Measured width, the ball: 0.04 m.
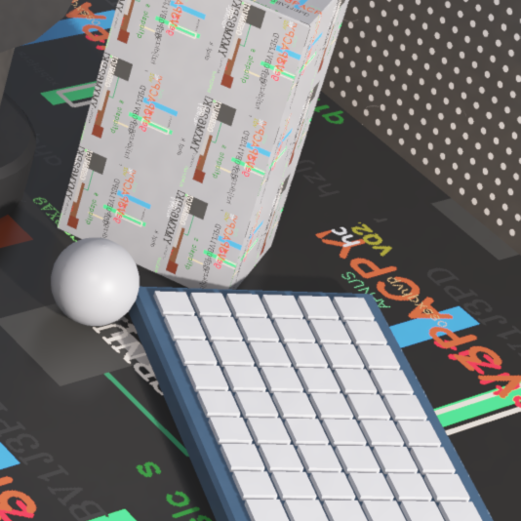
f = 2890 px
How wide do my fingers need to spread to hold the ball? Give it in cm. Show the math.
Real size = 4.0 cm (from the question)
Answer: 4.0 cm
